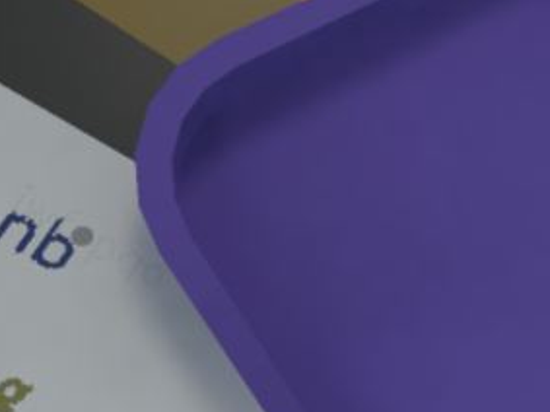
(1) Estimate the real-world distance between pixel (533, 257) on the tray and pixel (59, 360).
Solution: 15.6cm
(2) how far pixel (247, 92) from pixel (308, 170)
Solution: 3cm
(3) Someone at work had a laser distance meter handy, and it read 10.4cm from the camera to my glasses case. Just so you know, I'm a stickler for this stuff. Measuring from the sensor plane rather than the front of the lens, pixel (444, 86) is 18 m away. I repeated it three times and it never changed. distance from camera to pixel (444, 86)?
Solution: It looks closer to 18cm, so I'd double-check that 18 m.
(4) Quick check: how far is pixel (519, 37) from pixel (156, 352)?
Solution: 16.6cm
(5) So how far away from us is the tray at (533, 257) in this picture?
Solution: 17.9cm
